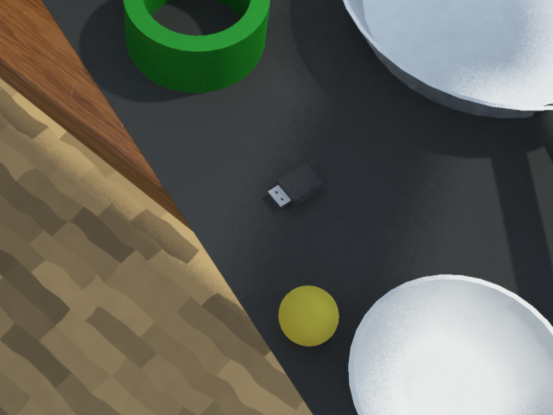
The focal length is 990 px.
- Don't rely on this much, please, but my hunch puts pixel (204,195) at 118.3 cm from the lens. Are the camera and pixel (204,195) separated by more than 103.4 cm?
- no
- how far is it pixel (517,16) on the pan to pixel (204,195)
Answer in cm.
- 27.9 cm or so.
